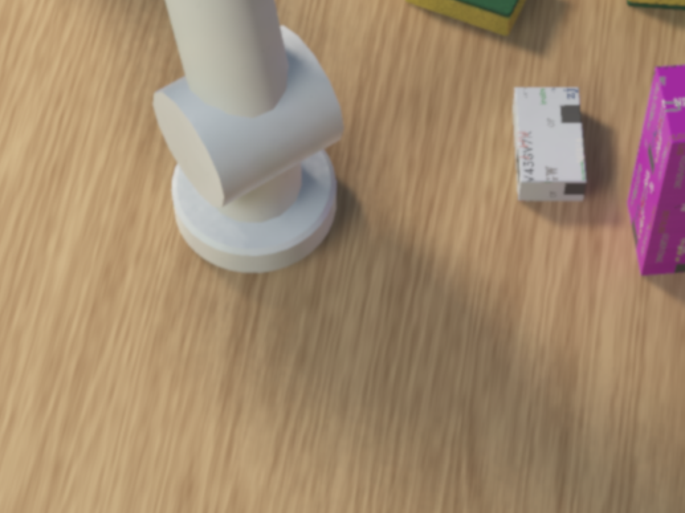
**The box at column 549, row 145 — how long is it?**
10 centimetres

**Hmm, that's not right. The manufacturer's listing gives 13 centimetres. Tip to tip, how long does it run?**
13 centimetres

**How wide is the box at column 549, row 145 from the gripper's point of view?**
7 centimetres

